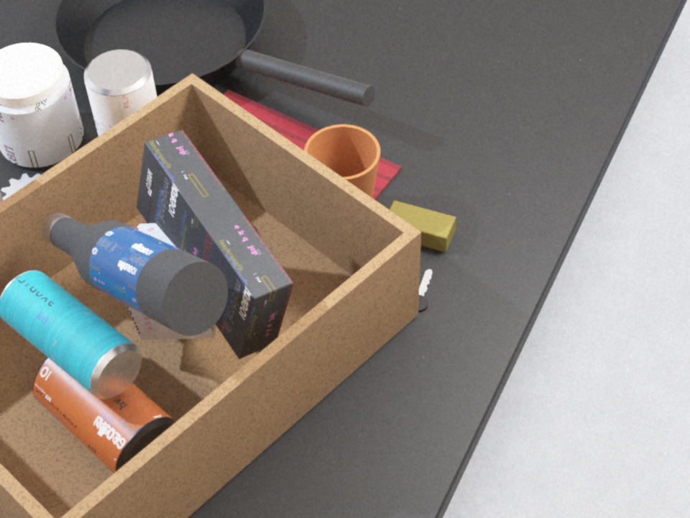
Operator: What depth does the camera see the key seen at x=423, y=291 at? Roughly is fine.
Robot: ~119 centimetres
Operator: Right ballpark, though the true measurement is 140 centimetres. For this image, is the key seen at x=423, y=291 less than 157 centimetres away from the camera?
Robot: yep
